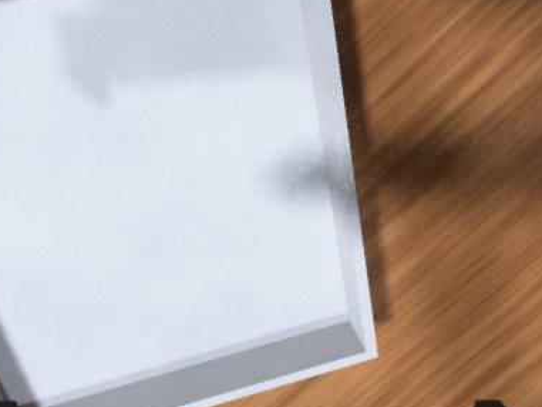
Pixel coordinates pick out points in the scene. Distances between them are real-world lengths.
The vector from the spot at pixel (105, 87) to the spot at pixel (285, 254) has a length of 12 cm.
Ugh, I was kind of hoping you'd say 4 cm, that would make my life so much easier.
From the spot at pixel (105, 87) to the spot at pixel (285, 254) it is 12 cm.
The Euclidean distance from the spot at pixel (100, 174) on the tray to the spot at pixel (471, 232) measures 19 cm.
